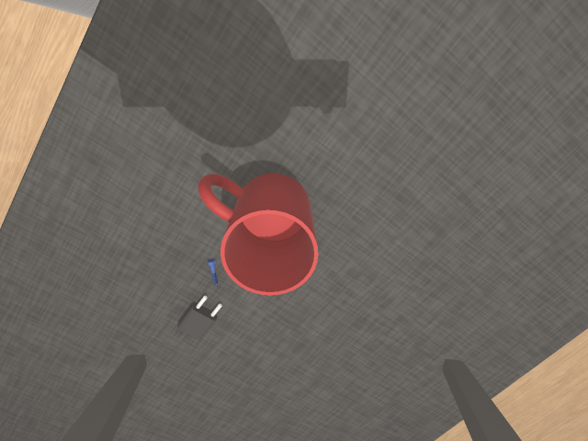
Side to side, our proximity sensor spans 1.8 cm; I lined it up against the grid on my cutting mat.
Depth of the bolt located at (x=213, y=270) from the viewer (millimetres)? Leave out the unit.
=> 363
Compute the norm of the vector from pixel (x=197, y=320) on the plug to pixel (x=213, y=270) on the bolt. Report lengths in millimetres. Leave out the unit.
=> 64
